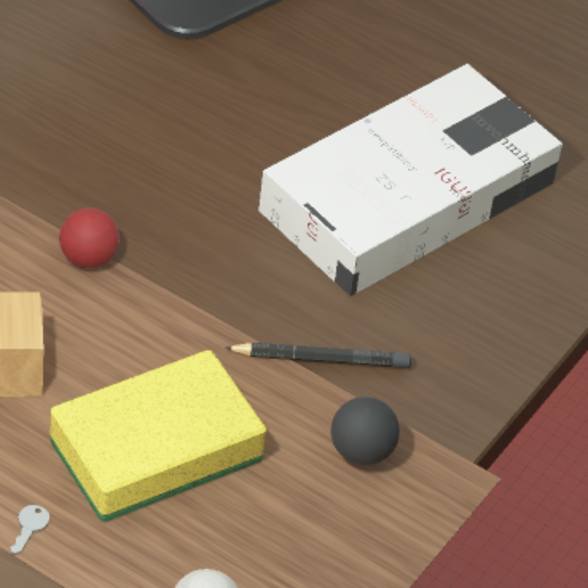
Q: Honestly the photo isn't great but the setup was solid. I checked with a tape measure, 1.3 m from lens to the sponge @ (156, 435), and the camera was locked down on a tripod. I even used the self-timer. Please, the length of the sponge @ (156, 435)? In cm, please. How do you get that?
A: Distance from the camera = 130.0 cm (as stated)
Endpoints: (67, 468), (246, 400)
Apparent size = √((246 − 67)² + (468 − 400)²) = 191 px
Focal length ≈ 2760 px
Actual size = distance from the camera × apparent size / focal length = 130.0 × 191 / 2760 = 9.0 cm
